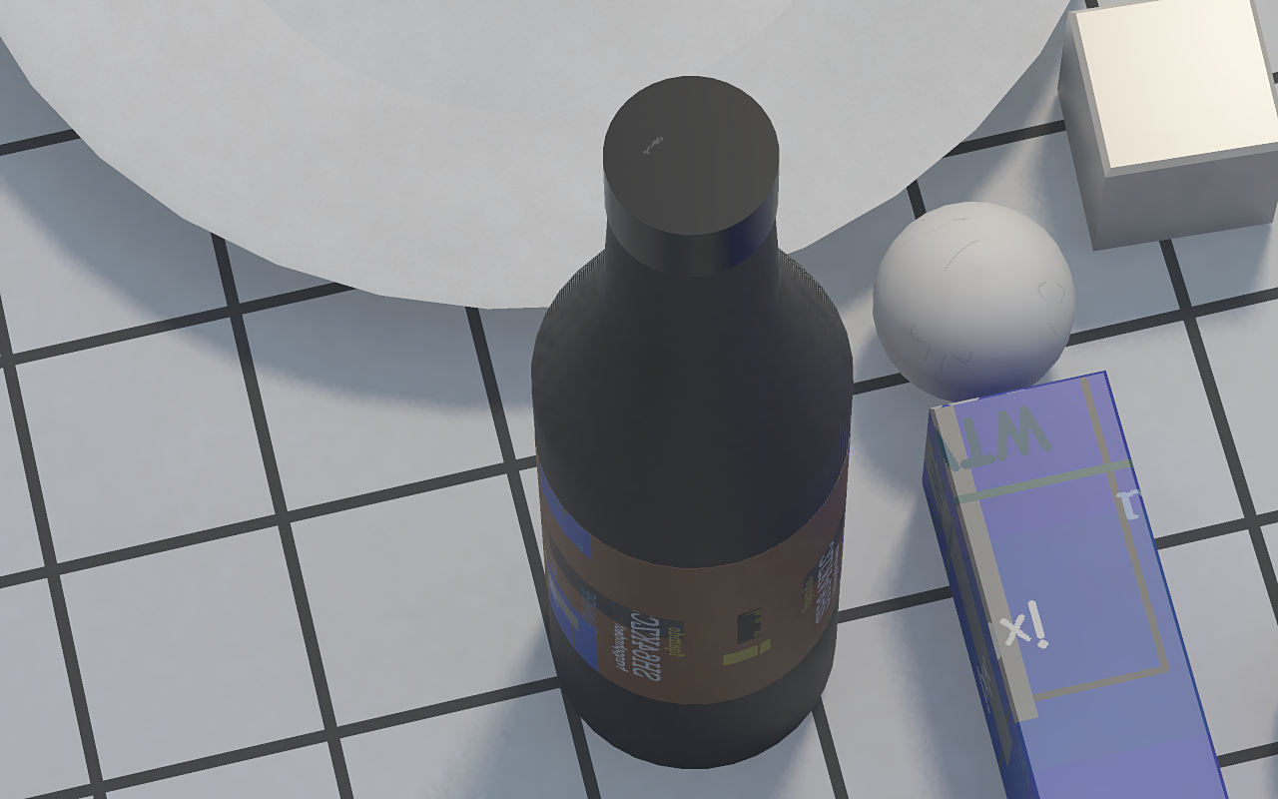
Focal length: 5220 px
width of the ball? roughly 42 mm
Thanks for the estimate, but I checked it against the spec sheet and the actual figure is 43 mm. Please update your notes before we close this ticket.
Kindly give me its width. 43 mm
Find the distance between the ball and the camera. roughly 1096 mm
